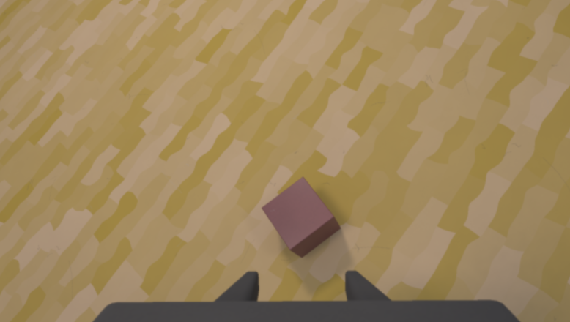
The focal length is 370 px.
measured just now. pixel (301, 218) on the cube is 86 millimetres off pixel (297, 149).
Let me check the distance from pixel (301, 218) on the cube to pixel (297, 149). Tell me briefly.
It comes to 86 millimetres.
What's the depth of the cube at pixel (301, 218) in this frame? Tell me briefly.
It's 275 millimetres away.
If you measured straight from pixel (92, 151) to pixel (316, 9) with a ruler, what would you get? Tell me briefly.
It comes to 285 millimetres.
